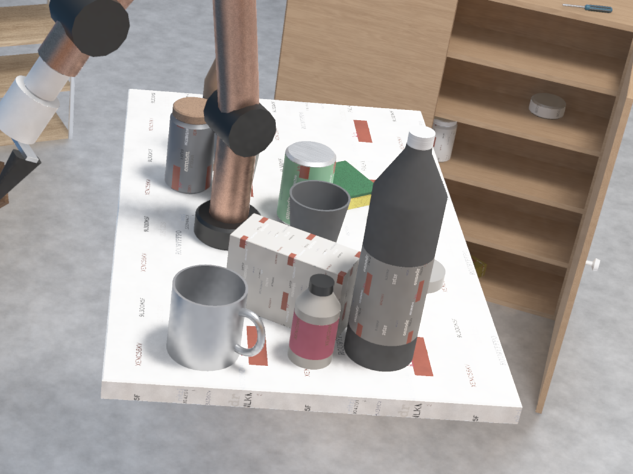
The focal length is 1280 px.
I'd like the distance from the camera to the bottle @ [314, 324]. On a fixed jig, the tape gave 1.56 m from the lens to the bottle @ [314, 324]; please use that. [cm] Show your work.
Distance from the camera: about 156.0 cm (from the question)
There's nothing to calculate: the depth is 156.0 cm.
